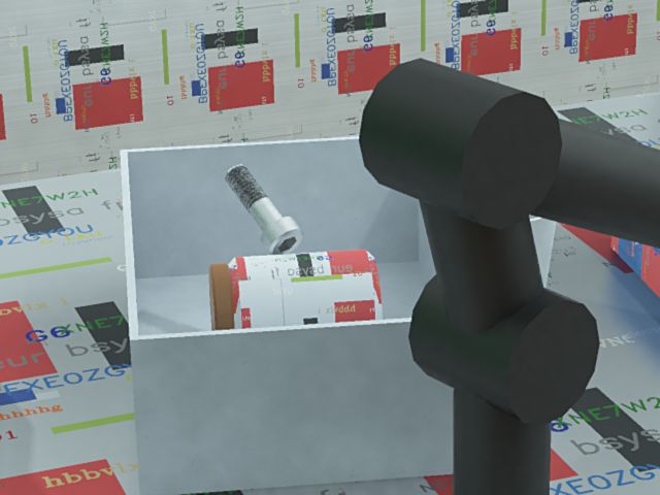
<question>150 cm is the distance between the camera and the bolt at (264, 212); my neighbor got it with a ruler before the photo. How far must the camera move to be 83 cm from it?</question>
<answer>67 cm.</answer>
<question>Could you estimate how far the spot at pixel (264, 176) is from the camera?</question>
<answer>~163.9 cm.</answer>
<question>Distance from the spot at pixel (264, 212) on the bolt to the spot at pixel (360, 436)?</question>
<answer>~24.4 cm.</answer>
